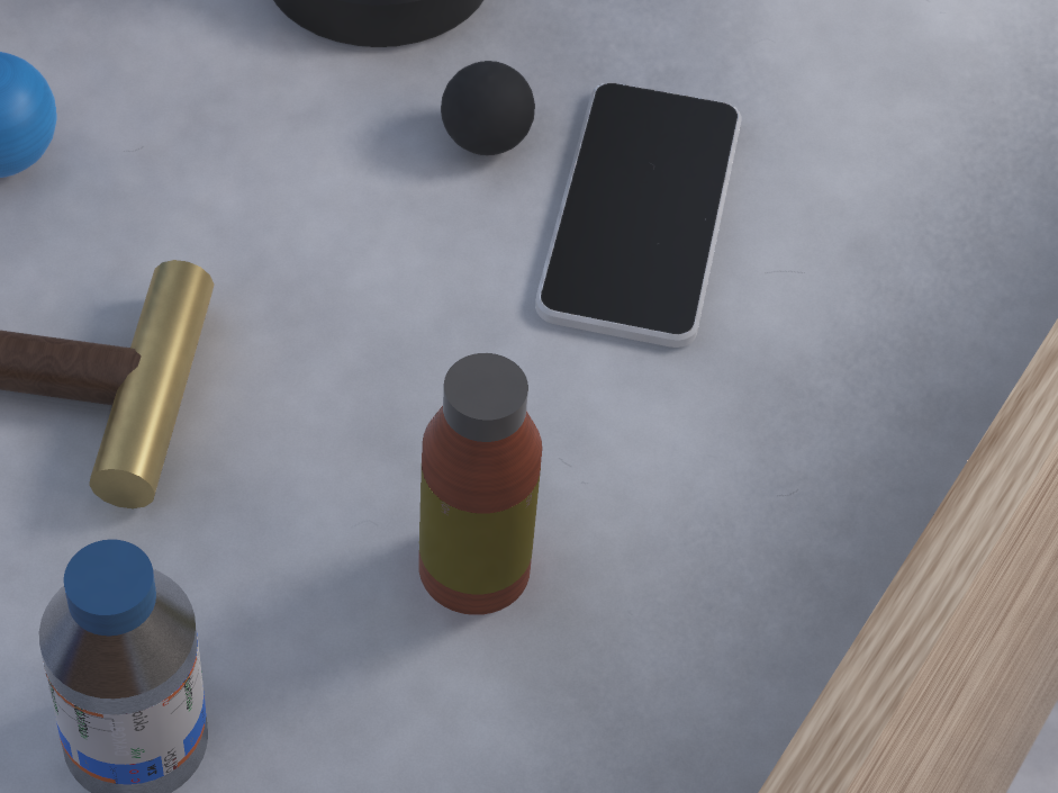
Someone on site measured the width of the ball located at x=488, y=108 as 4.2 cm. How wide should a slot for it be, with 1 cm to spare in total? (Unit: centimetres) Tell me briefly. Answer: Going by the figure you gave, it's 5.2 cm.
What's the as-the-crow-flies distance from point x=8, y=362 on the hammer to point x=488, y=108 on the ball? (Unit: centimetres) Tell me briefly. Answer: I get 24.2 cm.
